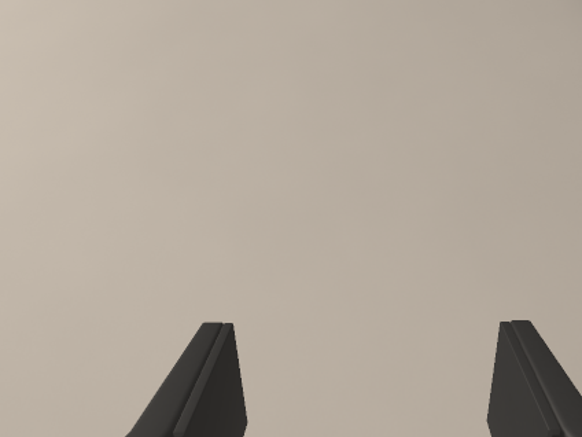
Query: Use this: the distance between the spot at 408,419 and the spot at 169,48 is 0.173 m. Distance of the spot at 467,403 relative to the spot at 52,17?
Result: 0.235 m.
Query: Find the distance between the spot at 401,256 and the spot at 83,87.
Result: 0.147 m.
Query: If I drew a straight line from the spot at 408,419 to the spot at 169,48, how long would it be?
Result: 0.173 m.
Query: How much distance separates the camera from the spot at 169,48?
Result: 0.212 m.
